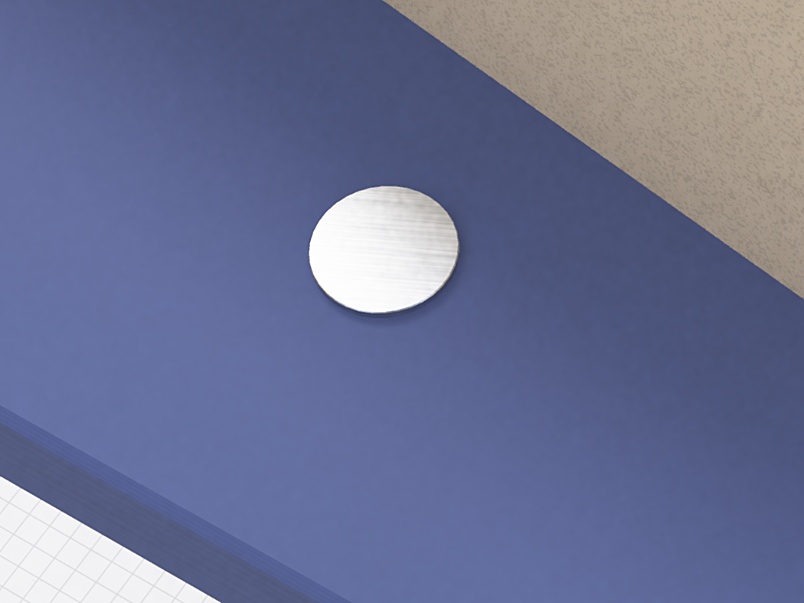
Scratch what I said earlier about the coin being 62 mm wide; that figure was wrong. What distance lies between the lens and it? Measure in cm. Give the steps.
Physical size ≈ 2.6 cm
Edge pixels: (309, 262), (458, 241)
Size in pixels = √((458 − 309)² + (262 − 241)²) = 150 px
Focal length ≈ 2870 px
Distance from the camera = focal length × physical size / size in pixels = 2870 × 2.6 / 150 = 49.7 cm
